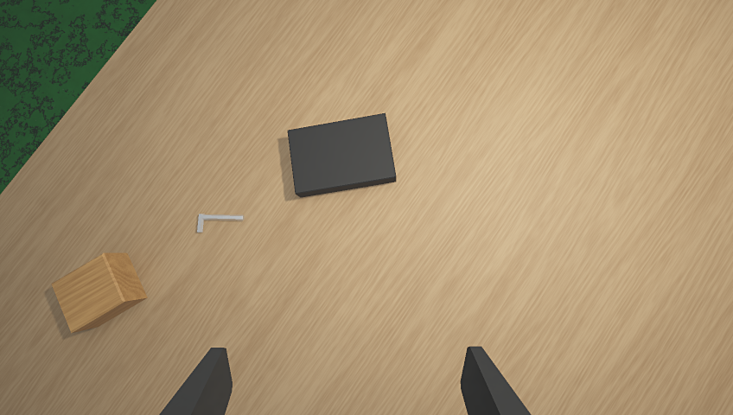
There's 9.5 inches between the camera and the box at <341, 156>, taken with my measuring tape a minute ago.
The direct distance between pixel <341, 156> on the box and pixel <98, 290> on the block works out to 7.2 inches.
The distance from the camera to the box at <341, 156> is 9.5 inches.
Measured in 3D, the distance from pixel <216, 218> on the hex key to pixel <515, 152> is 8.6 inches.
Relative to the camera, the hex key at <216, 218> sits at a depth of 10 inches.
